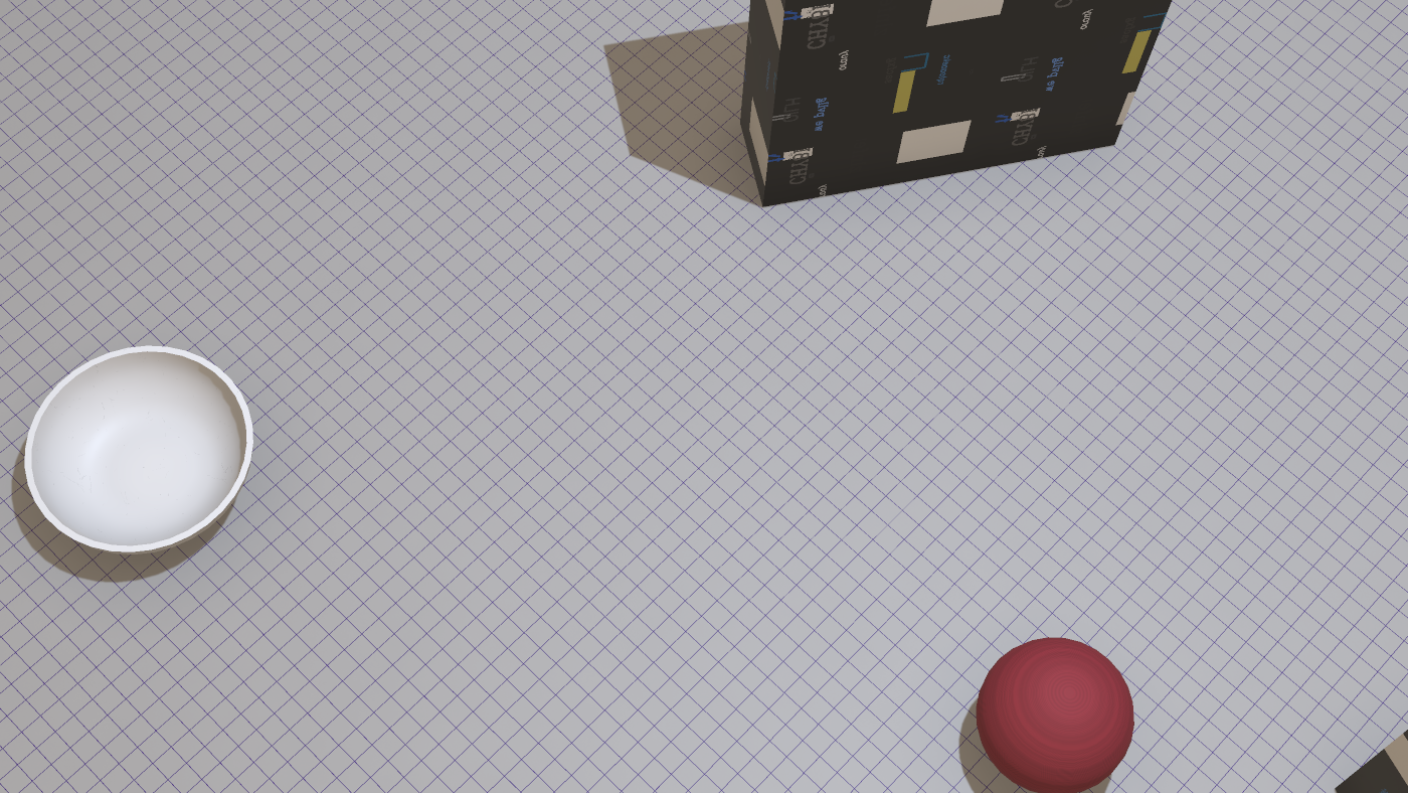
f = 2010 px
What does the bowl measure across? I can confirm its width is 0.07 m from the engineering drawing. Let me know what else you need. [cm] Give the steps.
Physical size = 7.0 cm (as stated)
Answer: 7.0 cm
